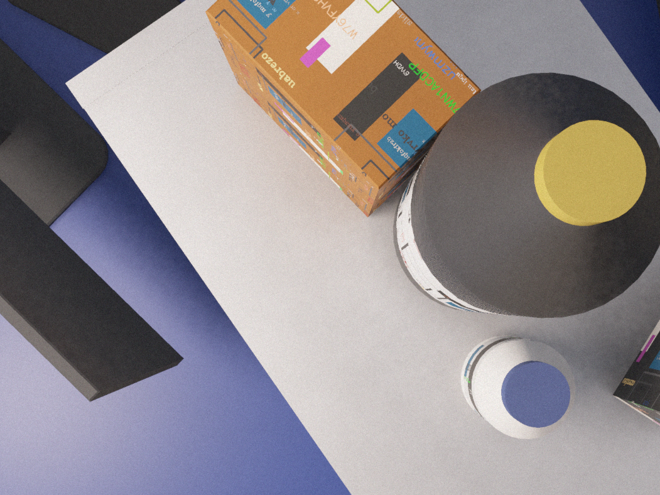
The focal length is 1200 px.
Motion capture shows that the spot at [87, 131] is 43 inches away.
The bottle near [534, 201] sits 15 inches from the camera.
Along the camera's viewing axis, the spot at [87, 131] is 43 inches out.
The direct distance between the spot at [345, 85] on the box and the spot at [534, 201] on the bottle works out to 6 inches.
